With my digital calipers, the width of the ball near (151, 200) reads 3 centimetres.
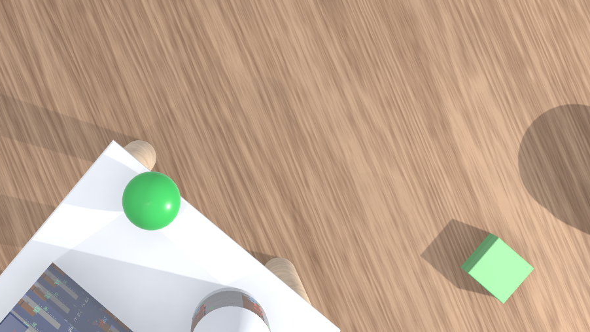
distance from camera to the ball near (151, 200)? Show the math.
Actual size = 3.0 cm (your figure)
Edge pixels: (122, 201), (180, 201)
Size in the image = 180 - 122 = 58 px
Focal length ≈ 1490 px
Depth = focal length × actual size / size in the image = 1490 × 3.0 / 58 = 77.1 cm
